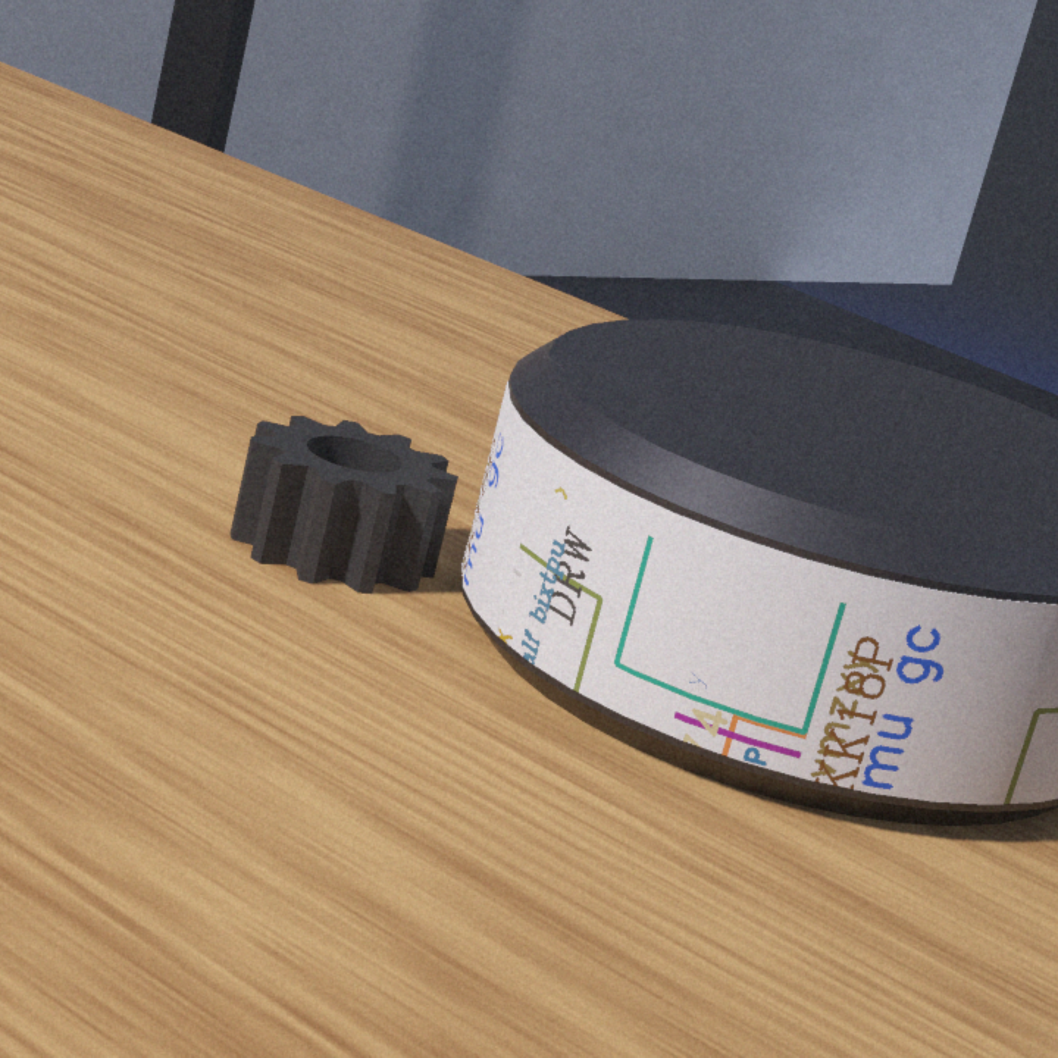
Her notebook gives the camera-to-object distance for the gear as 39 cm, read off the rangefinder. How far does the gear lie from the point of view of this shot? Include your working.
Distance ≈ 39.0 cm (as stated)
There's nothing to calculate: the depth is 39.0 cm.
